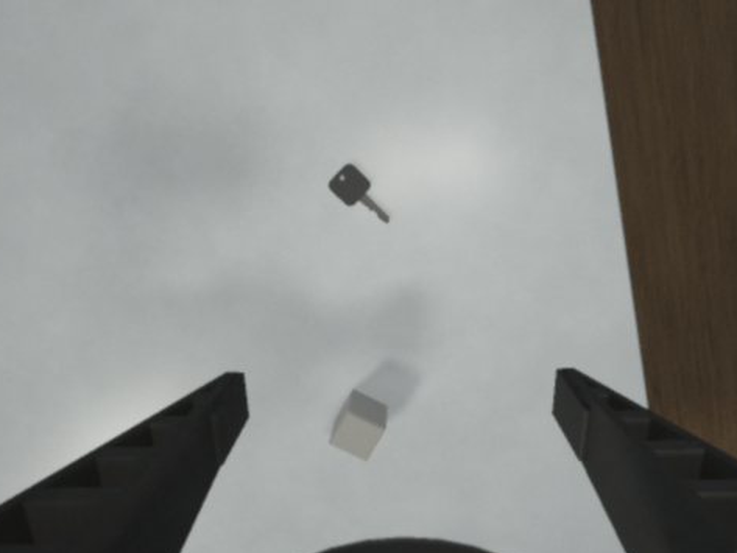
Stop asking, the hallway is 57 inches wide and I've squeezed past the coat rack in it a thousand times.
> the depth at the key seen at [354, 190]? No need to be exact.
13 inches.
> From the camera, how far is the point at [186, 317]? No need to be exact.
15 inches.
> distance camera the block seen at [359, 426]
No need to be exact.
14 inches.
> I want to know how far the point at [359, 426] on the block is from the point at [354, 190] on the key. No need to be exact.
8 inches.
